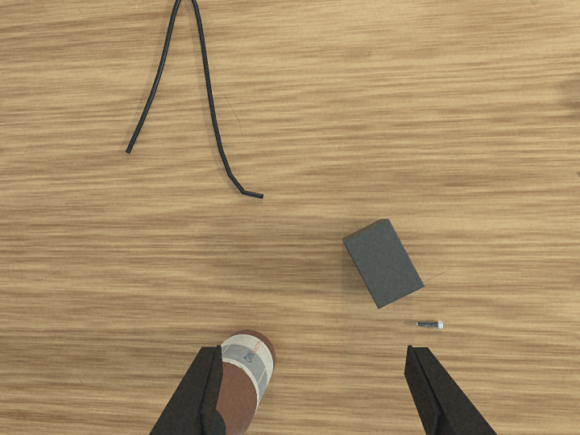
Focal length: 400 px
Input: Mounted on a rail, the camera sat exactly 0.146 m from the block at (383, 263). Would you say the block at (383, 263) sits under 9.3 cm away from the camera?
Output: No
